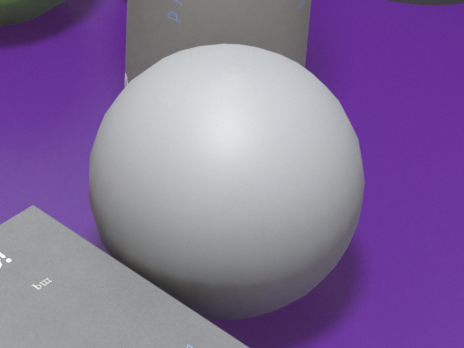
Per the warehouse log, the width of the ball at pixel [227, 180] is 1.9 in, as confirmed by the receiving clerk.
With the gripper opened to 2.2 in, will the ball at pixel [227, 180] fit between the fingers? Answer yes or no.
yes

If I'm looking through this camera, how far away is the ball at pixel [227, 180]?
approximately 14.8 in

